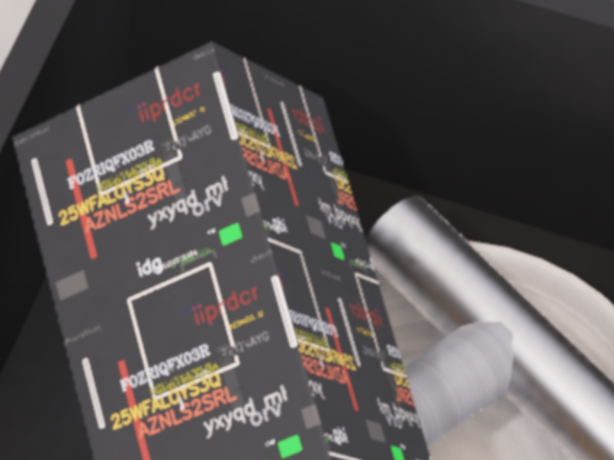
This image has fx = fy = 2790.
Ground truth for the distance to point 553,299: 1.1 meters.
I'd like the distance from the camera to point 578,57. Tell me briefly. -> Depth: 1.068 meters.
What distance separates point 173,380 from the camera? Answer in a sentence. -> That's 0.896 meters.
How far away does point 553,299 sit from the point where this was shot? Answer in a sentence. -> It's 1.1 meters away.
